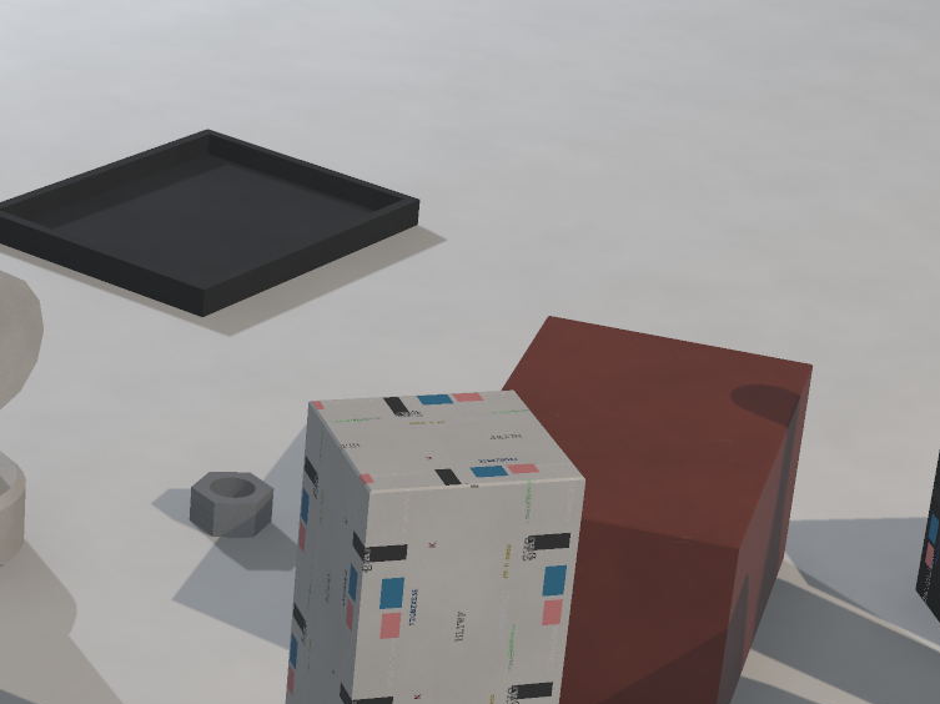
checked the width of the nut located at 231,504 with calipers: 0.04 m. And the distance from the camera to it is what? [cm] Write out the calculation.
Real size = 4.0 cm (as stated)
Edge pixels: (190, 502), (271, 505)
Apparent size = √((271 - 190)² + (505 - 502)²) = 81 px
Focal length ≈ 3100 px
Distance = focal length × real size / apparent size = 3100 × 4.0 / 81 = 153.1 cm
